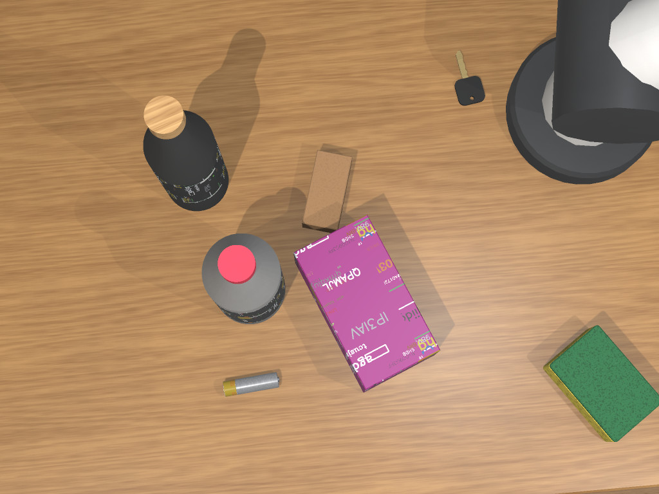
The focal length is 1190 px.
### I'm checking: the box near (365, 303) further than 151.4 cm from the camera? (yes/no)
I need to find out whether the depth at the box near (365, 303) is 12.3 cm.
no

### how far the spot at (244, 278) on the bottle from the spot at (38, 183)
approximately 28.8 cm

